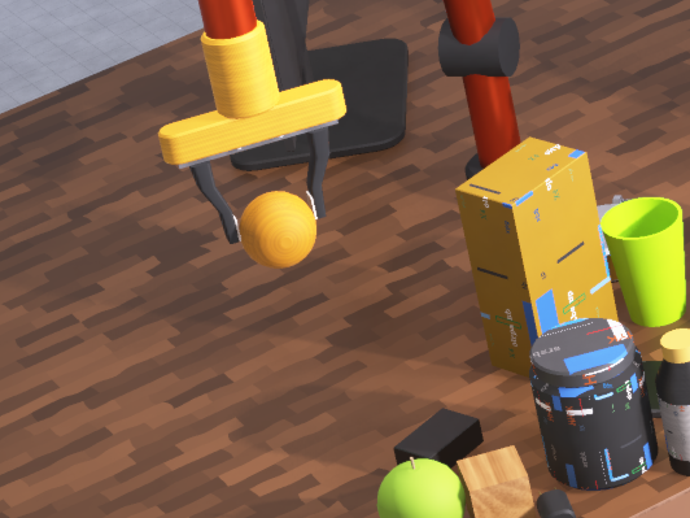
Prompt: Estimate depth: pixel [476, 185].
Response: About 3.04 meters

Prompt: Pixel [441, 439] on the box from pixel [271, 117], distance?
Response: About 0.32 meters

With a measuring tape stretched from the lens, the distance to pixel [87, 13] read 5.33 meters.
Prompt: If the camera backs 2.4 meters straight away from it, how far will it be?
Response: 7.73 meters

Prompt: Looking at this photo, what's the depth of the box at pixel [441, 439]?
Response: About 3 meters

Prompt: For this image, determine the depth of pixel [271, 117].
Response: About 2.87 meters

